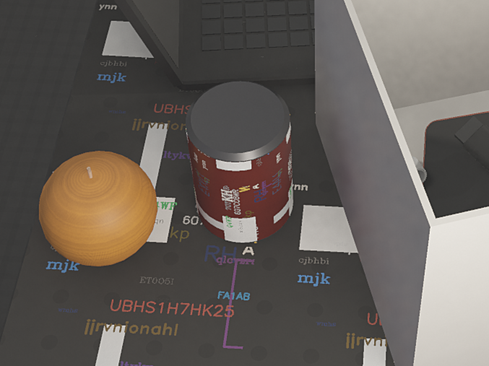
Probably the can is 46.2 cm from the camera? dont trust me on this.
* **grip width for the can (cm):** 7.1
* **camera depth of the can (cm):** 80
